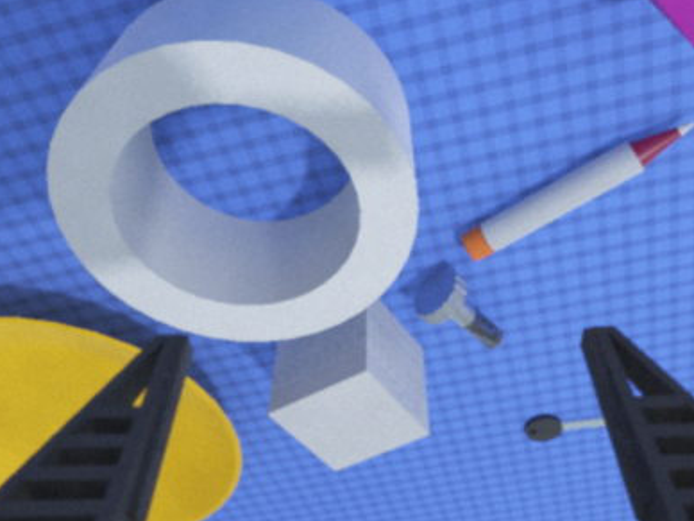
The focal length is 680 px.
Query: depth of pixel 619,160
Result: 9.3 inches from the camera.
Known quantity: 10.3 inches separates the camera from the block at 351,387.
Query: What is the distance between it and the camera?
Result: I'll go with the given 10.3 inches.
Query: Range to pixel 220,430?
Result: The depth is 12.8 inches.
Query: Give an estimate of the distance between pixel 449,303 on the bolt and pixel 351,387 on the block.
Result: Straight line: 2 inches.
